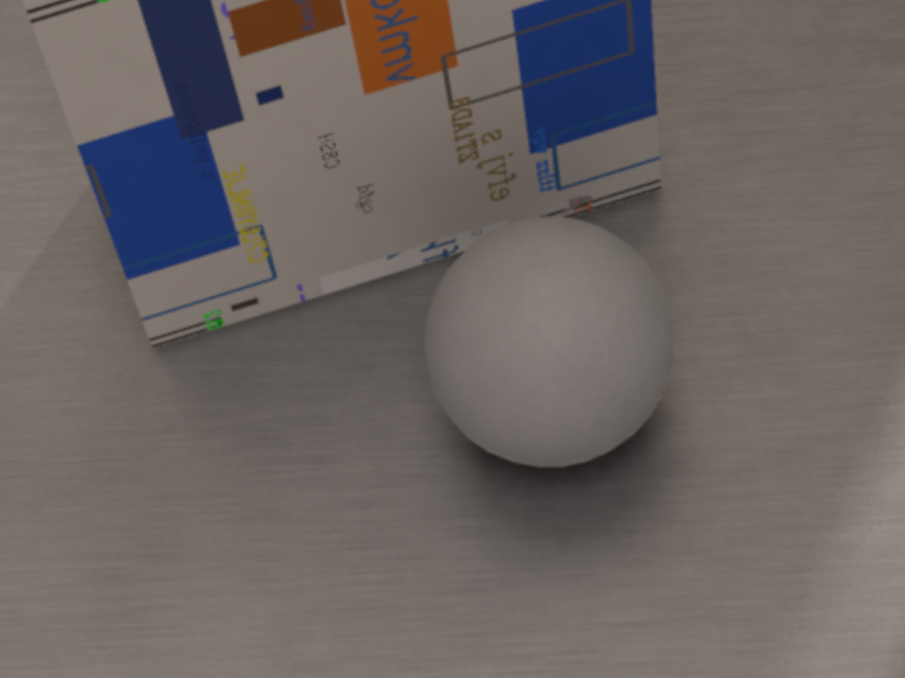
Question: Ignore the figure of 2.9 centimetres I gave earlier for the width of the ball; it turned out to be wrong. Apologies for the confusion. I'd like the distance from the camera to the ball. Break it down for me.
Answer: True size ≈ 3.9 cm
Edges: (461, 429), (636, 254)
Apparent size = sqrt((636 - 461)^2 + (429 - 254)^2) = 247 px
Focal length ≈ 2690 px
Distance from the camera = focal length * true size / apparent size = 2690 * 3.9 / 247 = 42.5 cm
